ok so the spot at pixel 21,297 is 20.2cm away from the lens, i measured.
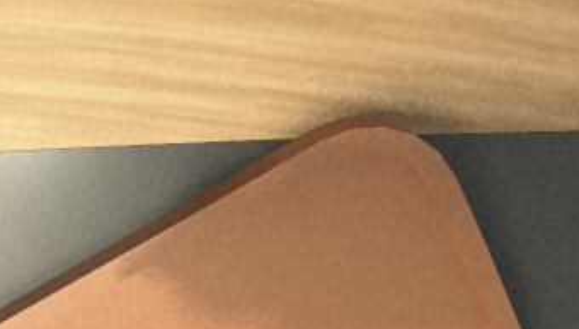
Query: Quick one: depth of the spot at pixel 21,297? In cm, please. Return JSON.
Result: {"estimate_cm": 20.2}
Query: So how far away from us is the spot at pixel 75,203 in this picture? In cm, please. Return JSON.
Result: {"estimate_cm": 19.7}
